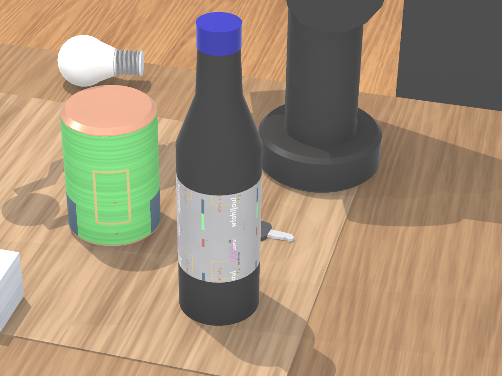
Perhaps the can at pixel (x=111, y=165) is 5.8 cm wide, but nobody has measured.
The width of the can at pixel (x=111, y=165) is 7.3 cm.
